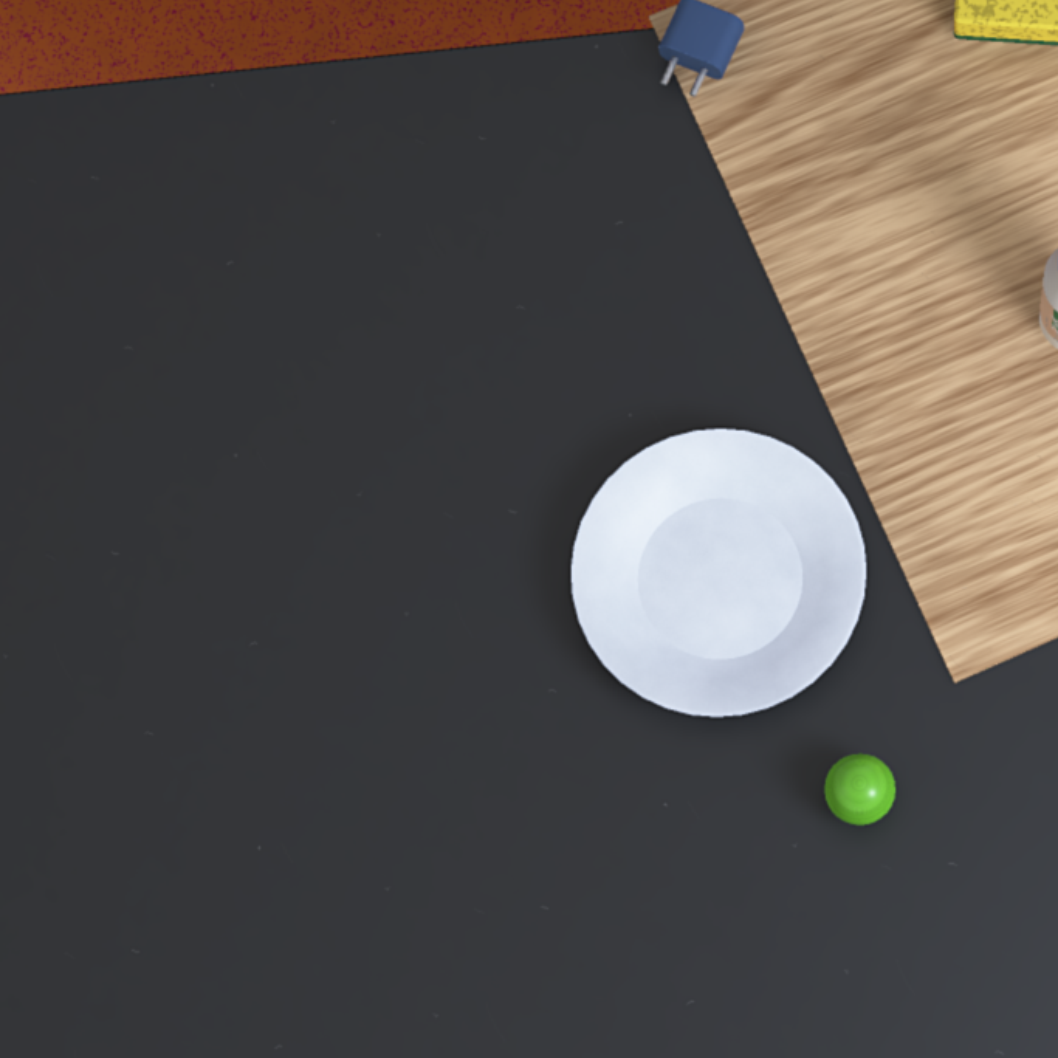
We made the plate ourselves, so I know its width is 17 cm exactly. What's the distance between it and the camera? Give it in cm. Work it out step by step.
Actual span = 17.0 cm, as given
Edges: (572, 573), (865, 573)
Span in pixels = 865 - 572 = 293 px
Focal length ≈ 3900 px
Distance from the camera = focal length × actual span / span in pixels = 3900 × 17.0 / 293 = 226.3 cm
